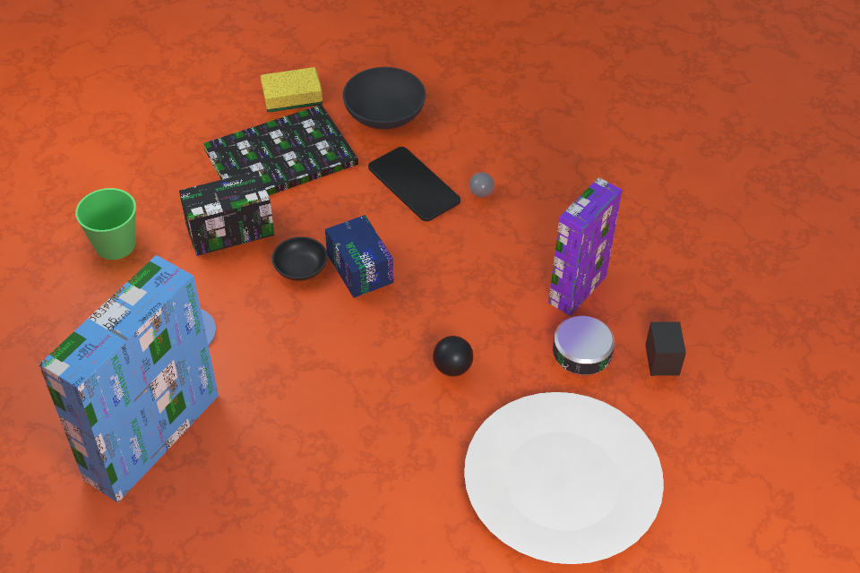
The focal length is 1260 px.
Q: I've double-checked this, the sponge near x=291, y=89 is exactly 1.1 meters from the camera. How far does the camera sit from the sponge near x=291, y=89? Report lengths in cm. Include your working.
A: Distance from the camera = 110.0 cm (as stated)
So the depth is 110.0 cm.
